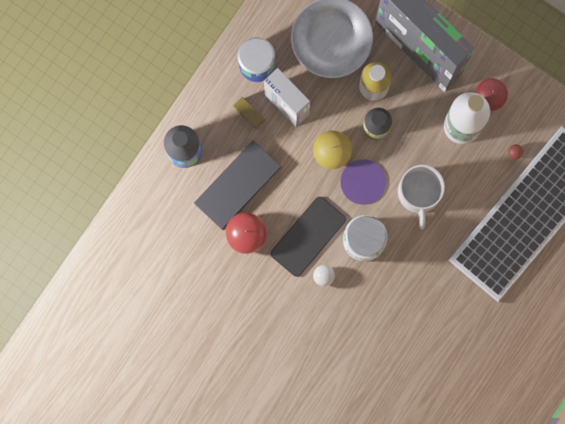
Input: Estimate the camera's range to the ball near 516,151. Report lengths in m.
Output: I'd estimate 4.02 meters.
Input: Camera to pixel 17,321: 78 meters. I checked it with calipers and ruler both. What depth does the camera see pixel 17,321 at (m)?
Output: About 4.65 meters, going by the photo. Is 78 meters a typo?
